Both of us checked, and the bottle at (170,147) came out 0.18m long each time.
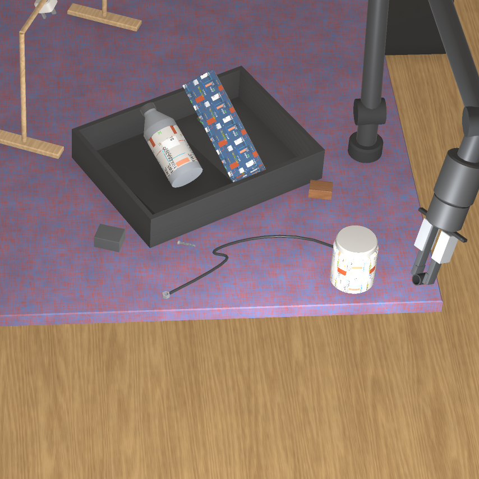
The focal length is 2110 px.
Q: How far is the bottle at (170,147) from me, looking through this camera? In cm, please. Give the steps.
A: Physical size ≈ 18.0 cm, as given
Edges: (145, 105), (189, 181)
Size in the image = √((189 − 145)² + (181 − 105)²) = 88 px
Depth = focal length × physical size ÷ size in the image = 2110 × 18.0 ÷ 88 = 431.6 cm
